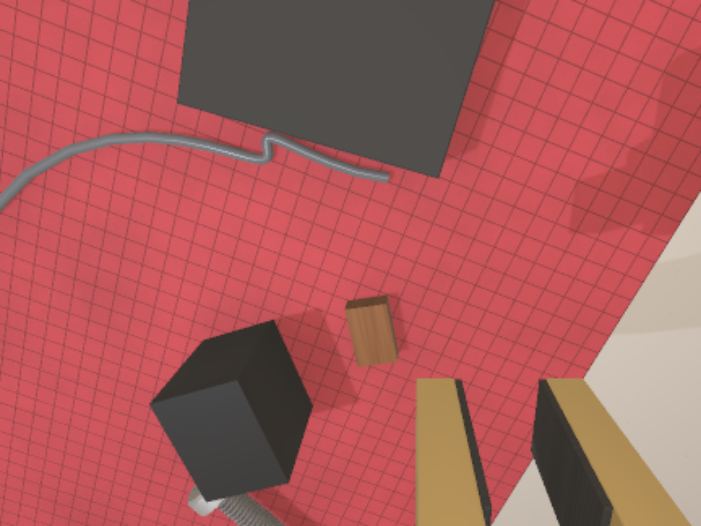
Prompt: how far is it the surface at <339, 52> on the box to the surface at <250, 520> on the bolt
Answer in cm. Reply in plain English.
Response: Around 25.8 cm.

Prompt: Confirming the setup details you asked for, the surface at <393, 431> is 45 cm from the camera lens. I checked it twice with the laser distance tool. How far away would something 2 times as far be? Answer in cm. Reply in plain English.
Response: It works out to 90 cm.

